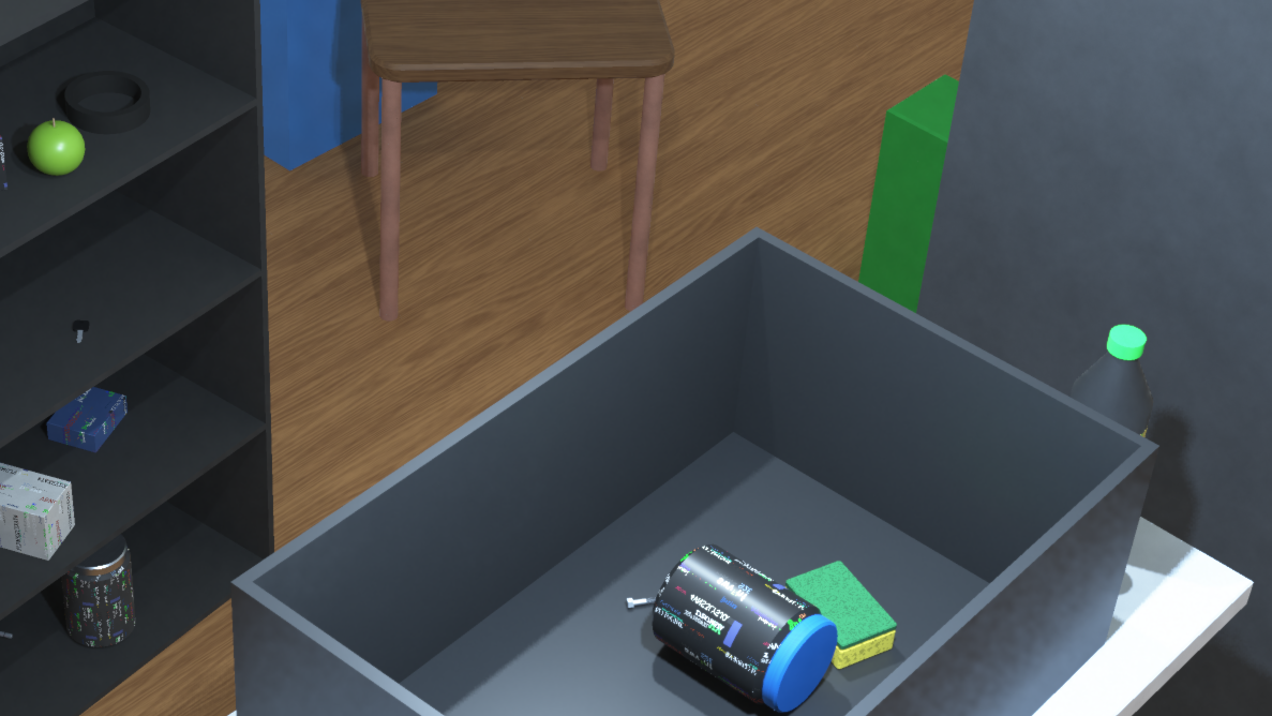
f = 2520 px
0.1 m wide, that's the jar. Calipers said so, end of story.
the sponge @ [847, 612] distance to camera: 2.35 m
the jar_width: 0.1 m
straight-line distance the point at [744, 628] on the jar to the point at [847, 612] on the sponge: 0.15 m
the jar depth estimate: 2.24 m
